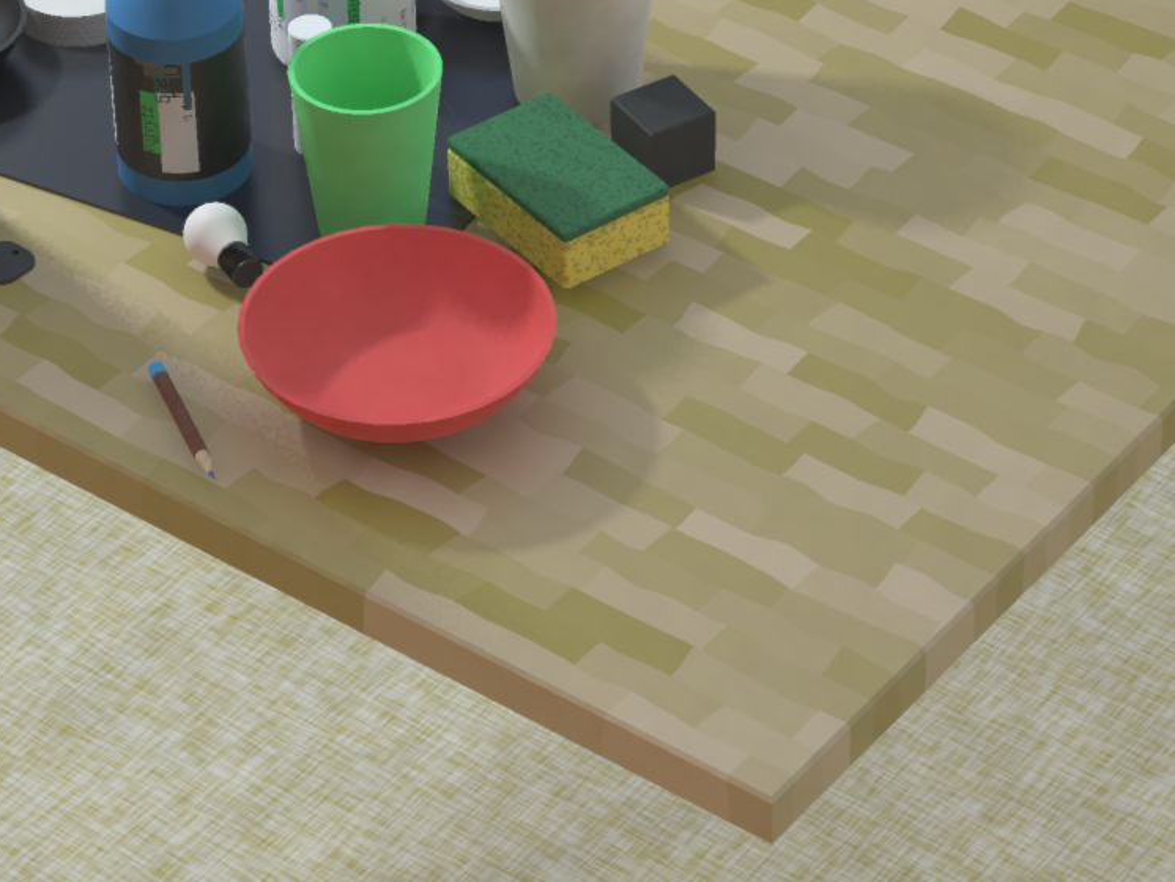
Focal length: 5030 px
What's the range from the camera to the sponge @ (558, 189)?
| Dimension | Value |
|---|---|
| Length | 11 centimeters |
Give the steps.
Physical span = 11.0 cm (as stated)
Opposite edges: (479, 123), (637, 254)
Span in the image = sqrt((637 - 479)**2 + (254 - 123)**2) = 205 px
Distance from the camera = focal length * physical span / span in the image = 5030 * 11.0 / 205 = 269.9 cm
